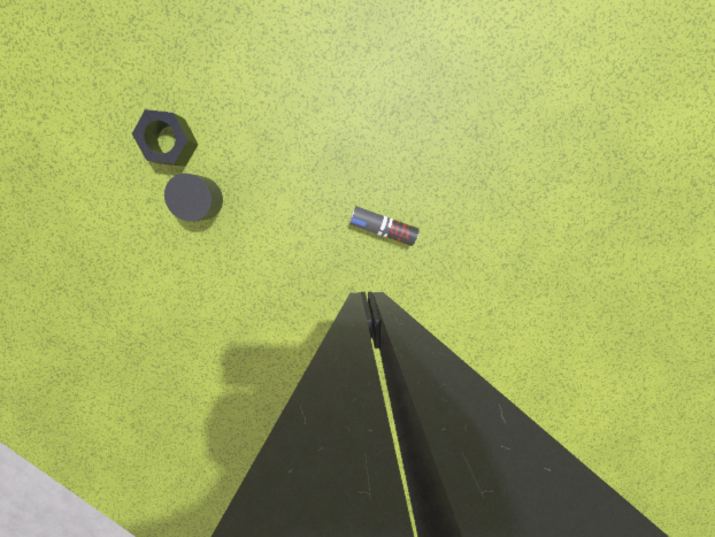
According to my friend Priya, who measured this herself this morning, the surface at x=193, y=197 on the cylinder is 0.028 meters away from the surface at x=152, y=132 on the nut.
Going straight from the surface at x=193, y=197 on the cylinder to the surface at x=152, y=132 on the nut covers 0.028 meters.
